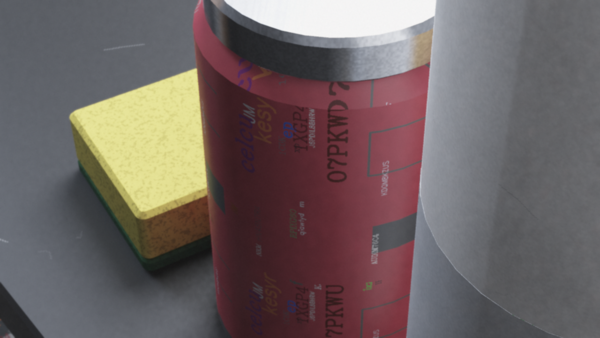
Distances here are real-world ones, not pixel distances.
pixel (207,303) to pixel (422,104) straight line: 0.149 m
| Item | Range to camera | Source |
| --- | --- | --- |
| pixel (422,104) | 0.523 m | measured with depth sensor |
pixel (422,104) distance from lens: 0.523 m
